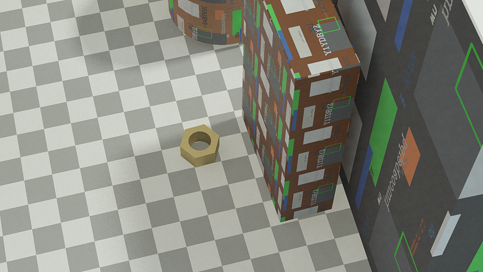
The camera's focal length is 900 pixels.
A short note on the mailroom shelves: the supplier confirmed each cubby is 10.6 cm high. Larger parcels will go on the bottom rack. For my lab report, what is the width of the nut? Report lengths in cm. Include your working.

Depth ≈ 64.8 cm
Endpoints: (181, 141), (217, 150)
Size in the image = √((217 − 181)² + (150 − 141)²) = 37 px
True size = depth × size in the image ÷ focal length = 64.8 × 37 ÷ 900 = 2.7 cm
